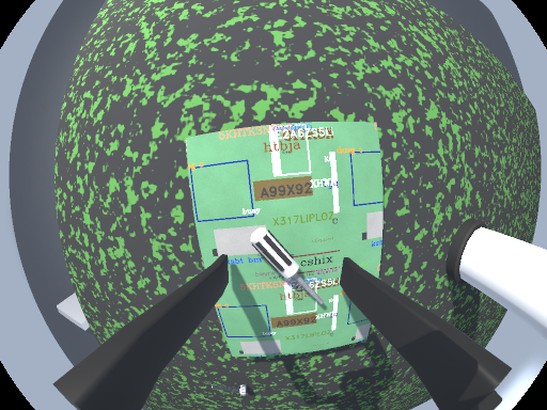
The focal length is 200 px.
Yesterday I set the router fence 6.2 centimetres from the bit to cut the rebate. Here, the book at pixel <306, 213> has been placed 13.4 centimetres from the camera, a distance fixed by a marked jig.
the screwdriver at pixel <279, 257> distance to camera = 12.4 centimetres.
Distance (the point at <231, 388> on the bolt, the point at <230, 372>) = 3.7 centimetres.
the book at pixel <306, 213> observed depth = 13.4 centimetres.
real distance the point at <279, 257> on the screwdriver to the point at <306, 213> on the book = 3.6 centimetres.
